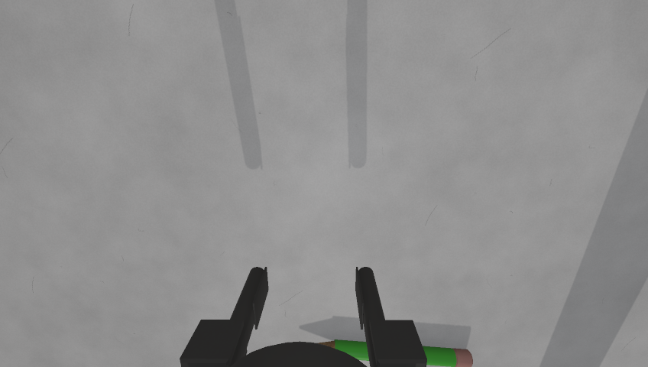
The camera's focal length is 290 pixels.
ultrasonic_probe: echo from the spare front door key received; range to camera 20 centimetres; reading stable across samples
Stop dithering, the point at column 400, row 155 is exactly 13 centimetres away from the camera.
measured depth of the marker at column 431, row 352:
16 centimetres.
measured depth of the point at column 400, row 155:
13 centimetres.
